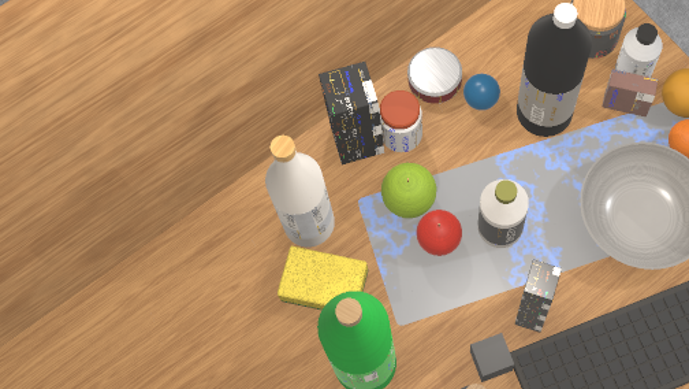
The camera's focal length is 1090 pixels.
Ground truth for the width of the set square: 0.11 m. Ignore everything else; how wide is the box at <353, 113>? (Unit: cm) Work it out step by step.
Depth ~ 150.3 cm
Edge pixels: (330, 119), (377, 106)
Size in the image = sqrt((377 - 330)**2 + (119 - 106)**2) = 49 px
Physical size = depth * size in the image / focal length = 150.3 * 49 / 1090 = 6.8 cm
